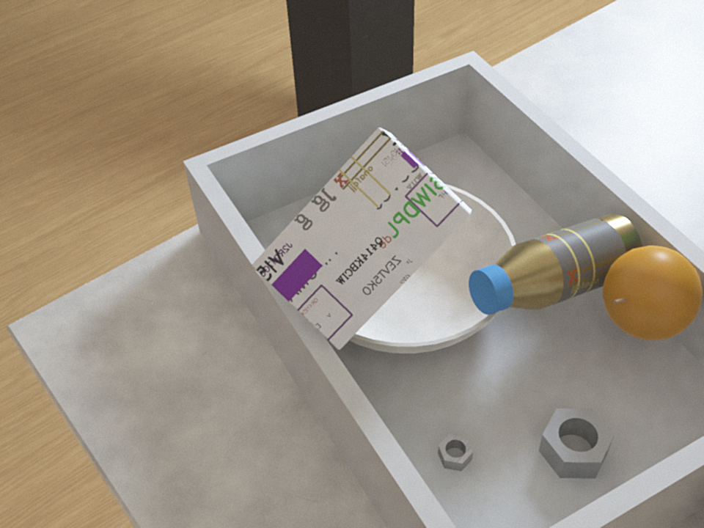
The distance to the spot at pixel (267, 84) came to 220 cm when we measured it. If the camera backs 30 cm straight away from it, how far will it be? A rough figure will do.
Going by the figure you gave, it's 250 cm.
